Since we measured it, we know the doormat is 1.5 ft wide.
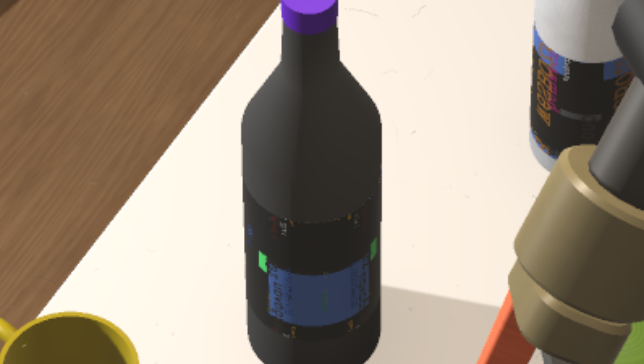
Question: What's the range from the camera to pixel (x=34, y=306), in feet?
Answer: 13.2 ft.

